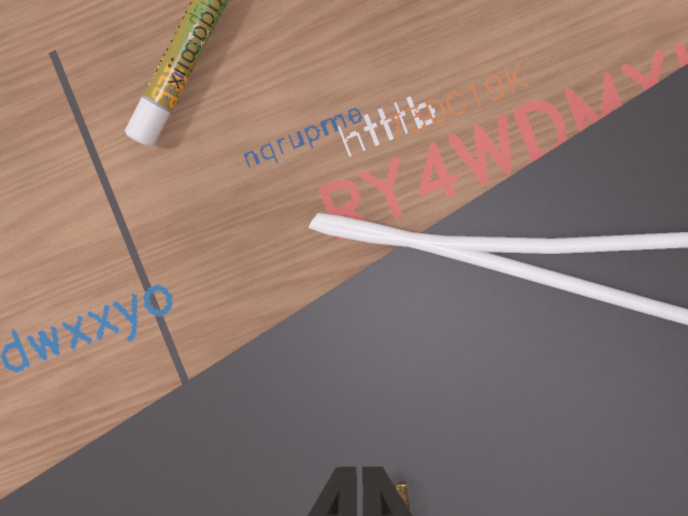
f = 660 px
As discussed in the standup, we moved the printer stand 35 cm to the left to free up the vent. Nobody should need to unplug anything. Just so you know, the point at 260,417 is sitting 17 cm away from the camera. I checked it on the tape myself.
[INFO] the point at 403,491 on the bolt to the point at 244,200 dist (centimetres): 8.3
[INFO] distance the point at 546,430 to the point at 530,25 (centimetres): 9.9
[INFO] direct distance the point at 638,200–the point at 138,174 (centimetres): 12.4
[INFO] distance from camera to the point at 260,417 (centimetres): 17
